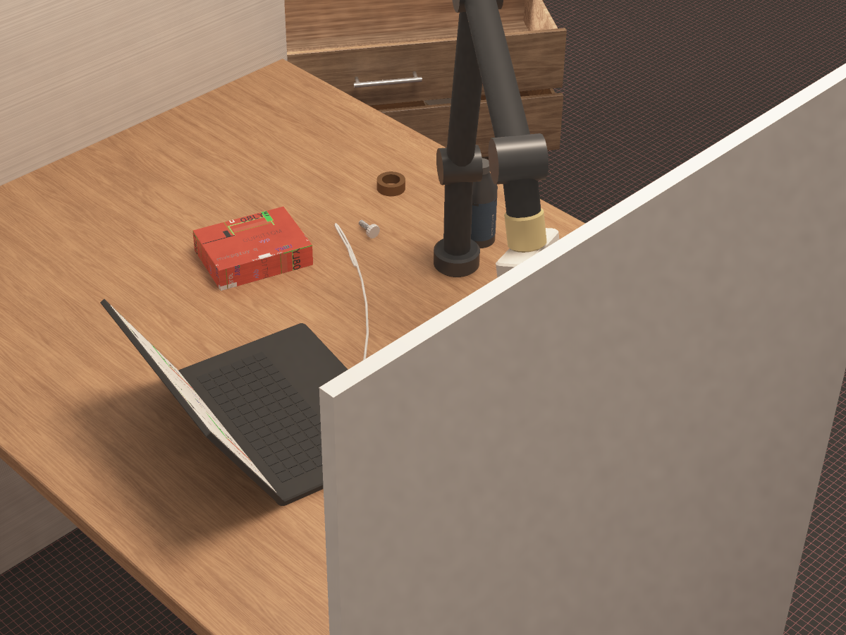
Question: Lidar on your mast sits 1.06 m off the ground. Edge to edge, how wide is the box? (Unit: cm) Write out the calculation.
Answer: Distance: about 254.9 cm
Opposite edges: (202, 261), (303, 233)
Size in pixels = sqrt((303 - 202)^2 + (261 - 233)^2) = 105 px
Focal length: about 1560 px
Actual size = distance * size in pixels / focal length = 254.9 * 105 / 1560 = 17.2 cm
